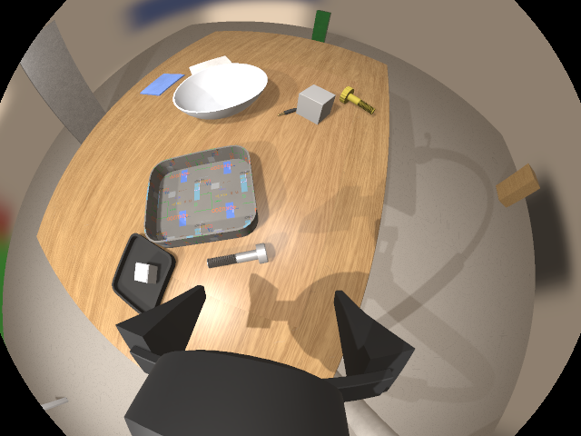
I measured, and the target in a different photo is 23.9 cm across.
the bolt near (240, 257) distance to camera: 20.6 cm
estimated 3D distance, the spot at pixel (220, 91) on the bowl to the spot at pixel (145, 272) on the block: 35.4 cm
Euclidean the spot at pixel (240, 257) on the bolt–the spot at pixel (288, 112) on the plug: 25.5 cm
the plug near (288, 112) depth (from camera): 30.6 cm
